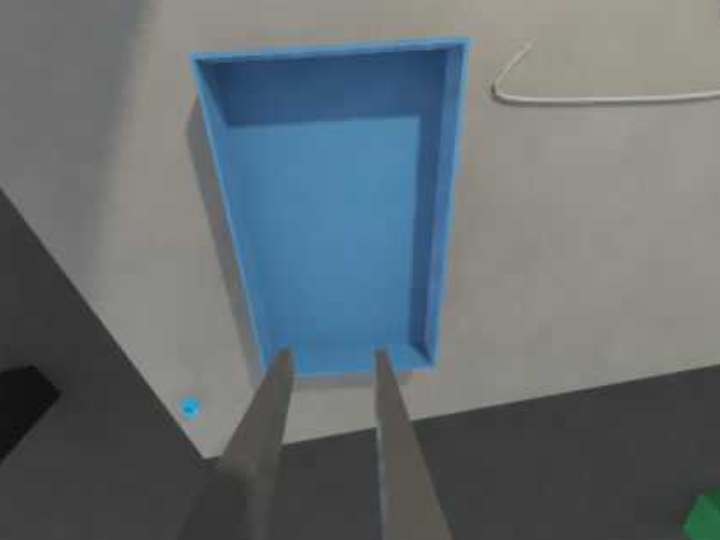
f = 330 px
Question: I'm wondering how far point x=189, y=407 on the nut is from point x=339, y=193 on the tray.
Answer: 27 centimeters

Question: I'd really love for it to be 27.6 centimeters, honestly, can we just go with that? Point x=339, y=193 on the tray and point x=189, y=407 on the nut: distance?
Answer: 27 centimeters

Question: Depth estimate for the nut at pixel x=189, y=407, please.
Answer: 33.5 centimeters

